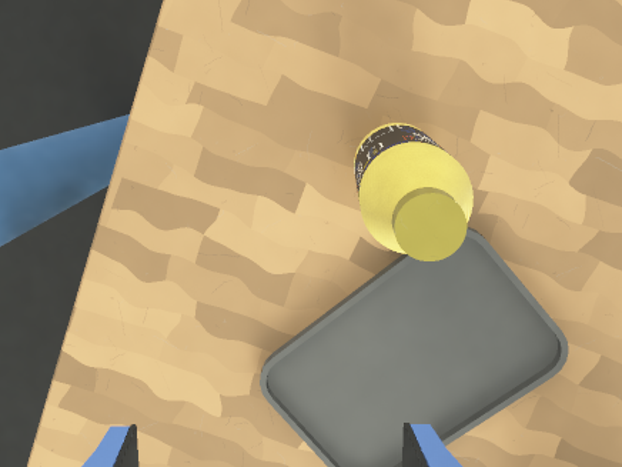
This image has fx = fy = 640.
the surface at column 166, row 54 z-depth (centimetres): 43
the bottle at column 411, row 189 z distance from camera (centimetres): 29
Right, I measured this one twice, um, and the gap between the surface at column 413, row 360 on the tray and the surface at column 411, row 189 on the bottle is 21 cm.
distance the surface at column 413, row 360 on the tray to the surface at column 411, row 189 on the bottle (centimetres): 21
